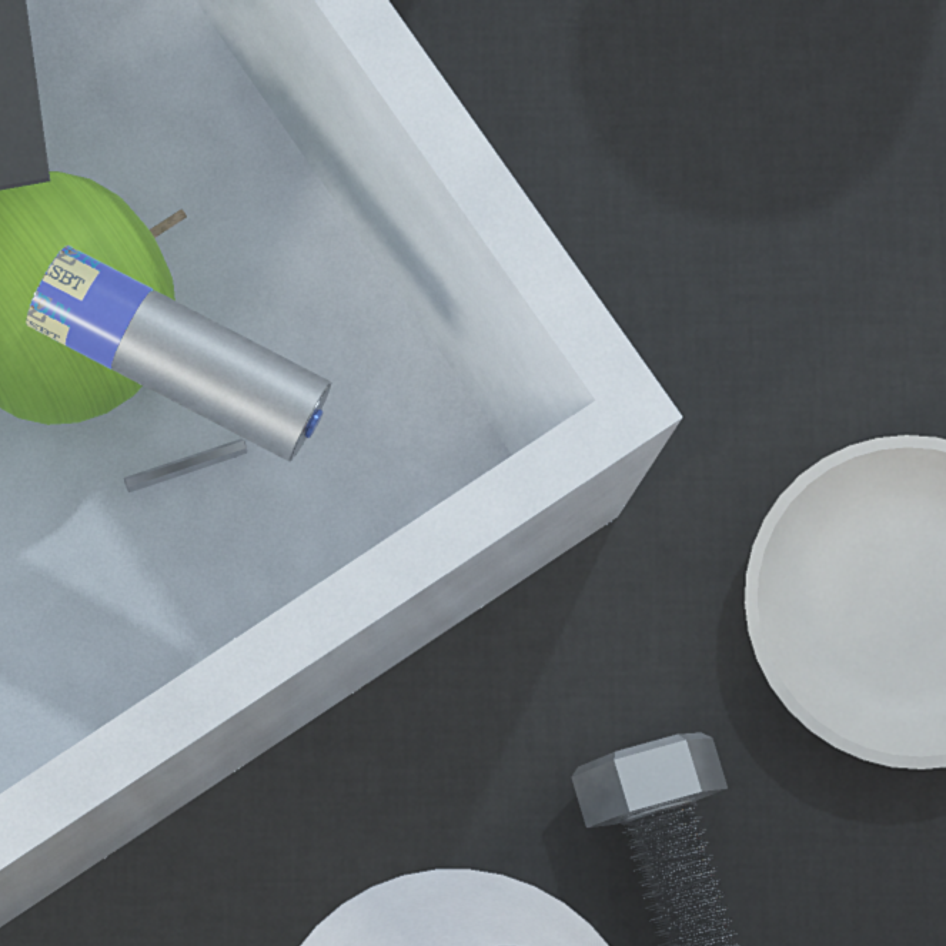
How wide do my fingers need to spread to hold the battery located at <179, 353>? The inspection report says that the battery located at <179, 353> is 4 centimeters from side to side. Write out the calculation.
True size = 4.0 cm (given)
No estimate is needed, so the answer is 4.0 cm.
